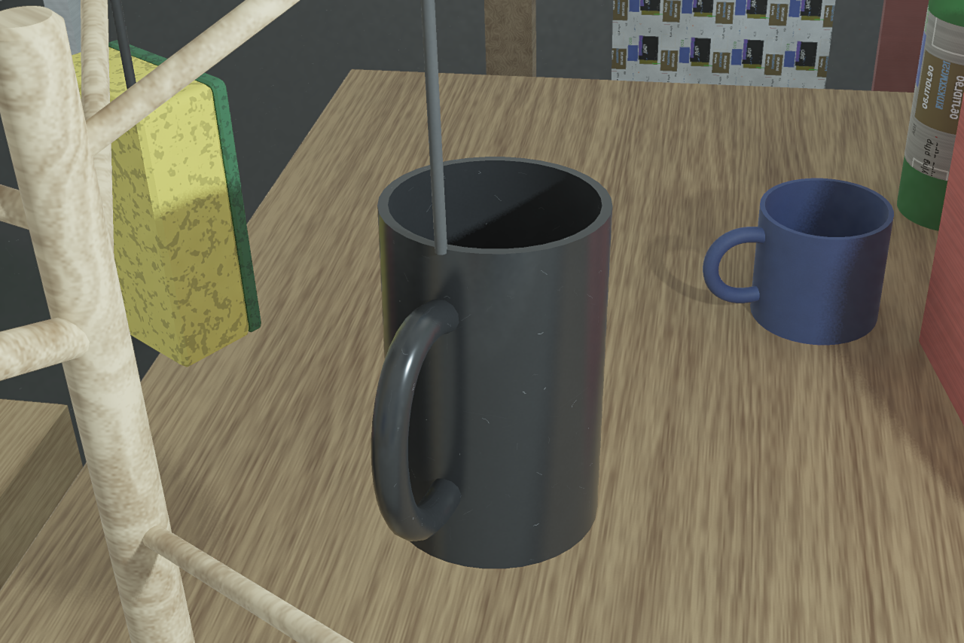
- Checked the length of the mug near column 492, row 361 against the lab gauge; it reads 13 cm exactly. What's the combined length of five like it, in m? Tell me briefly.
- It works out to 0.65 m.
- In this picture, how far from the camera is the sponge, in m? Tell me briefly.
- The camera is 0.518 m from the sponge.
